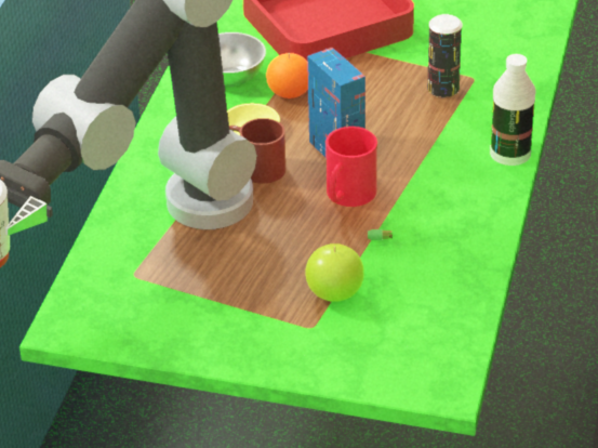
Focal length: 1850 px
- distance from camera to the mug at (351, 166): 2.78 m
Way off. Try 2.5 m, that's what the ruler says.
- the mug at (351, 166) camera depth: 2.5 m
